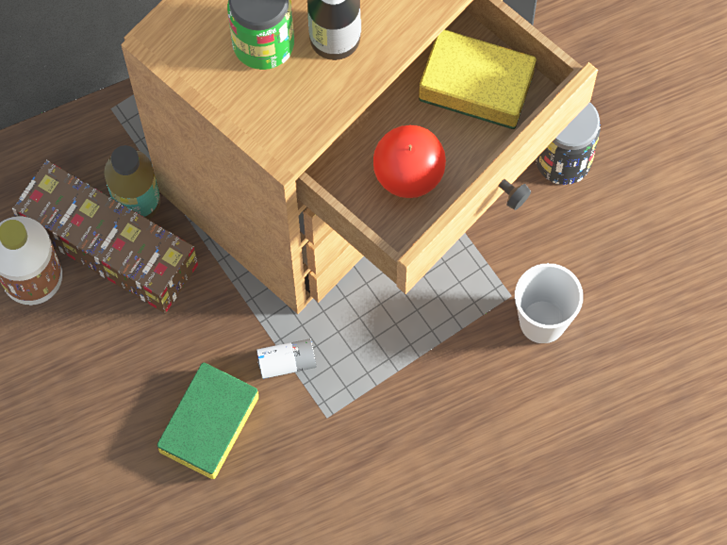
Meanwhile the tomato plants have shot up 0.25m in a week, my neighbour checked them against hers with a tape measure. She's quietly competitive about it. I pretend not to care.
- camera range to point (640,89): 2.6m
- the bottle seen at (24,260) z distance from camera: 2.4m
